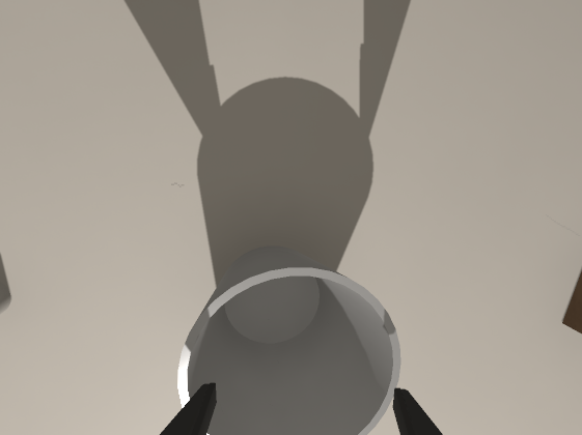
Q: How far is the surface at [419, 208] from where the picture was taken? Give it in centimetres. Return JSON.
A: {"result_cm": 22.3}
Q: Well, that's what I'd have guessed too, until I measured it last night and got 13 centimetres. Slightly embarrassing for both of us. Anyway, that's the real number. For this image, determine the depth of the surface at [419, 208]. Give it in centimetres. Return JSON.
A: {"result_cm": 13}
